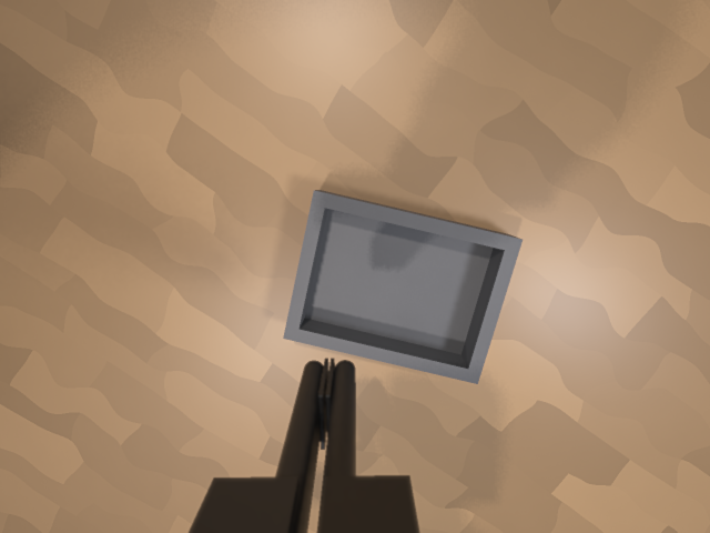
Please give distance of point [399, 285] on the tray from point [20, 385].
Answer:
22.3 cm
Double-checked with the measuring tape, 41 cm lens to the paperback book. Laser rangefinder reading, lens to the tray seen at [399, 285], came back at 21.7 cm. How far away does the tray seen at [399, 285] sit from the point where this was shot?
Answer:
21.7 cm
